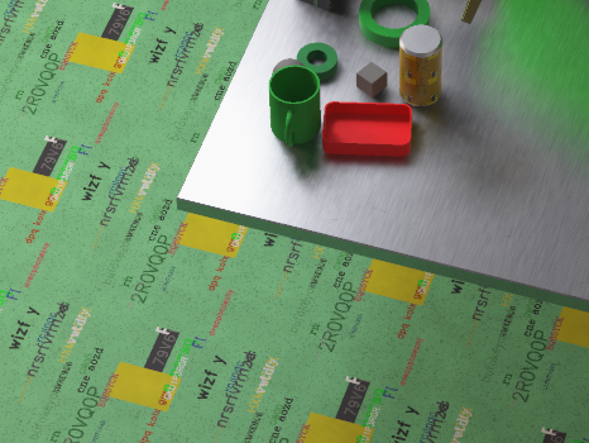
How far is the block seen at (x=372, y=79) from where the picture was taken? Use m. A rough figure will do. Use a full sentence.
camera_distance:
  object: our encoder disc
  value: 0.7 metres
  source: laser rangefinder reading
The block seen at (x=372, y=79) has a depth from the camera of 4.6 metres.

